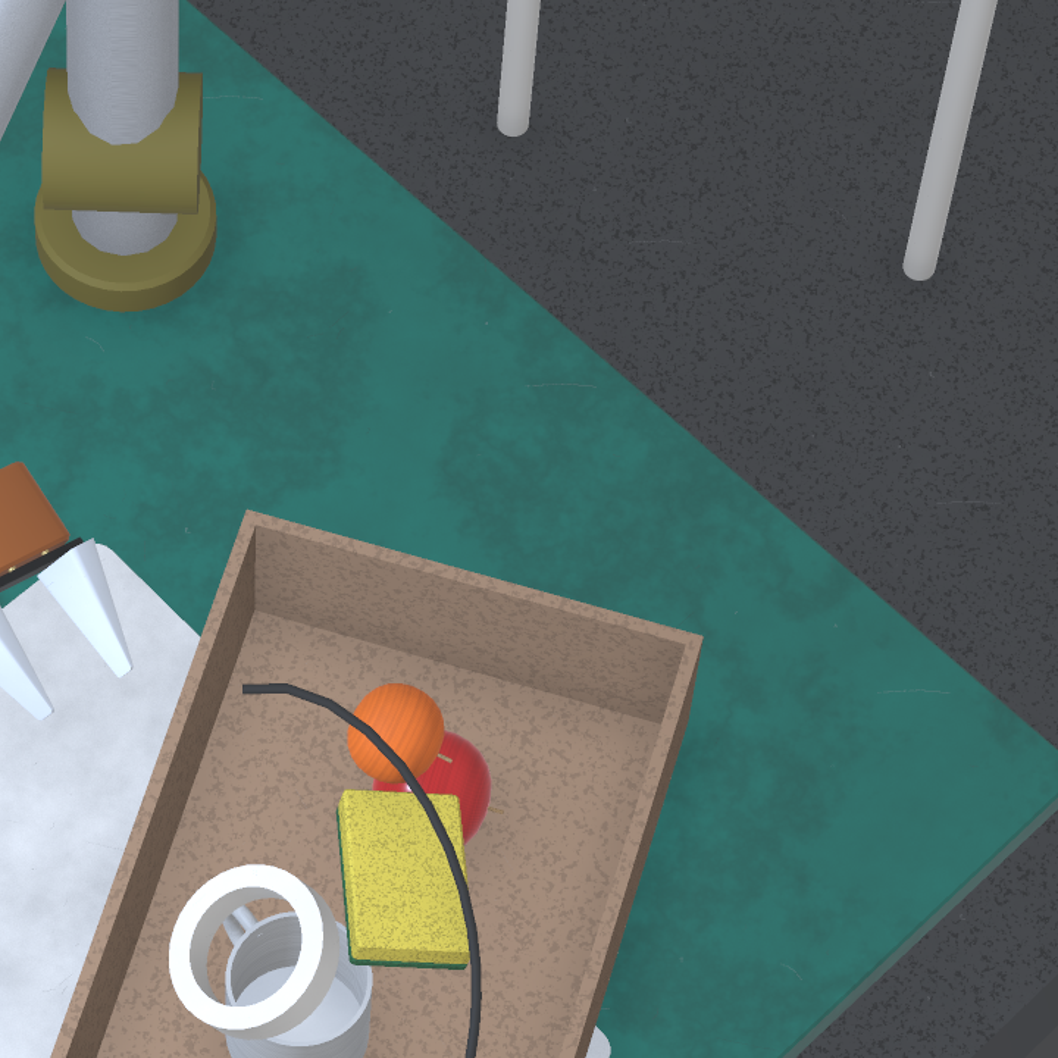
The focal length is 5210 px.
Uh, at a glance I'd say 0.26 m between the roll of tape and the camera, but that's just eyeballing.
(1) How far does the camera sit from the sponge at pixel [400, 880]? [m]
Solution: 3.2 m
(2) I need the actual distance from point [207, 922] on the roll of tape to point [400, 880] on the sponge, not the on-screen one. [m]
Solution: 0.12 m
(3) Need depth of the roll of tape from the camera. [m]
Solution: 3.2 m
